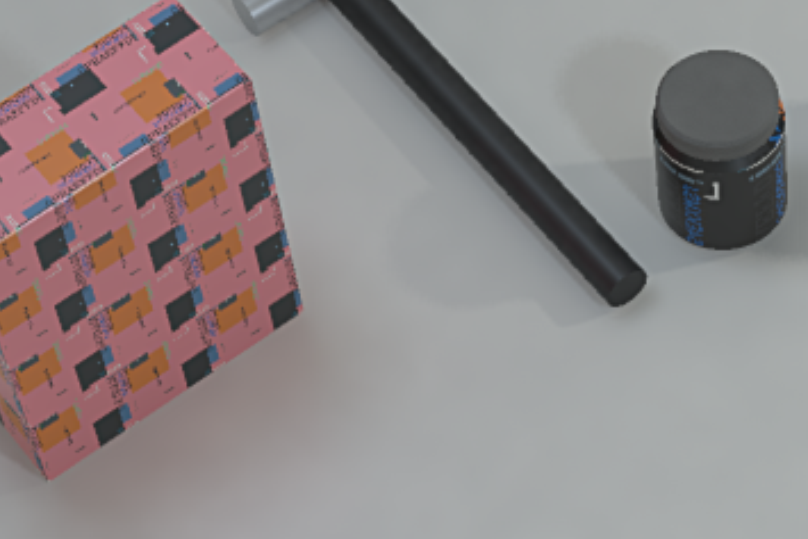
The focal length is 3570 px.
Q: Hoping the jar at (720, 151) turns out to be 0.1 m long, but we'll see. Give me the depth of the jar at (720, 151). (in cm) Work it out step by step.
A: Actual size: about 10.5 cm
Edges: (720, 51), (720, 249)
Size in pixels = 249 - 51 = 198 px
Depth = focal length * actual size / size in pixels = 3570 * 10.5 / 198 = 189.3 cm
